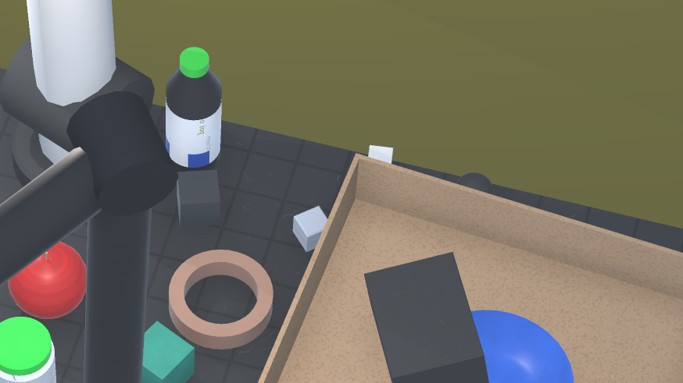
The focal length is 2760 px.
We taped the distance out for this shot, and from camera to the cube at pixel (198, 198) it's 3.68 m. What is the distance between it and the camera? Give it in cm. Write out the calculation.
Depth ≈ 368.0 cm (as stated)
No estimate is needed, so the answer is 368.0 cm.
